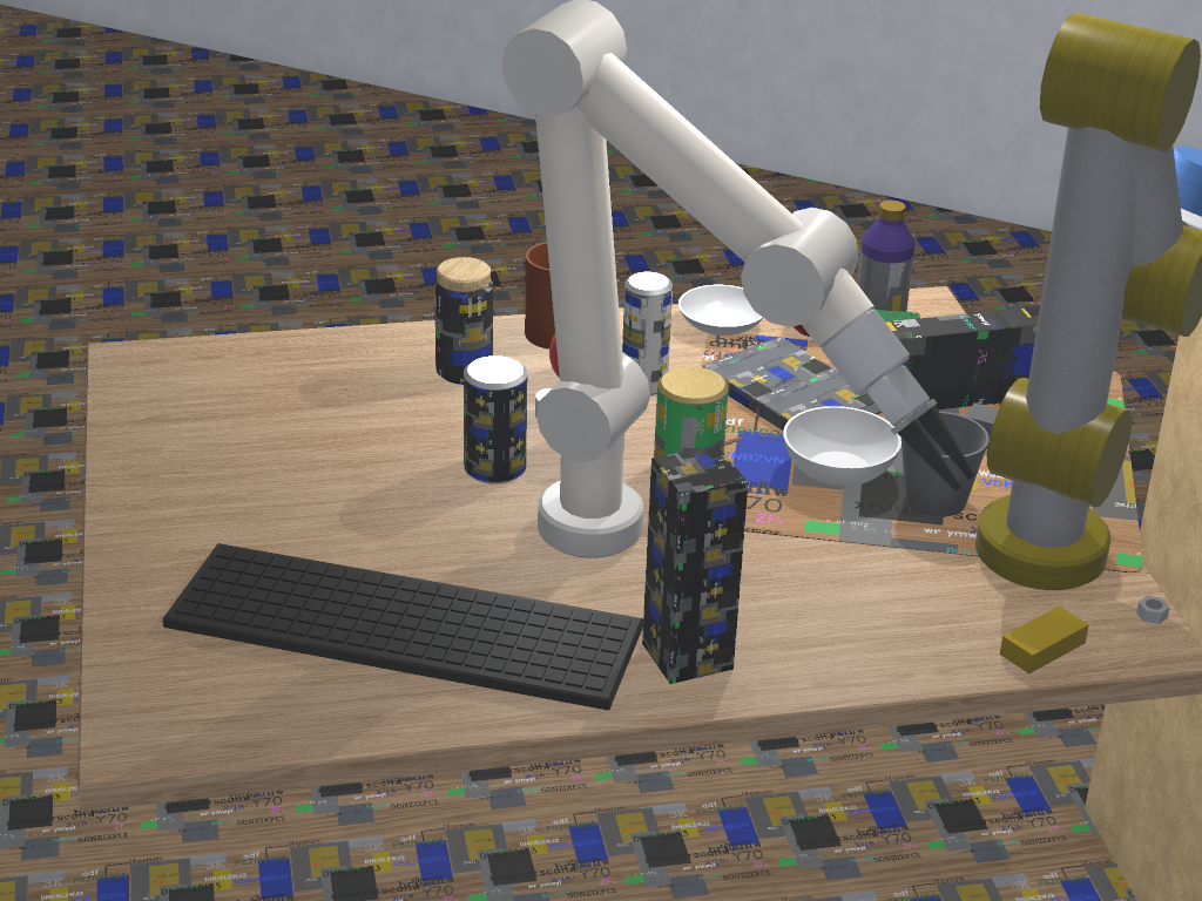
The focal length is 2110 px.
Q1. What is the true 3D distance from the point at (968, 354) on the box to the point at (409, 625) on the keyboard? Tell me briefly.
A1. Straight line: 0.74 meters.

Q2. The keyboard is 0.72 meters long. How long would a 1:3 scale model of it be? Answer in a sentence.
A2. That would be 0.24 meters.

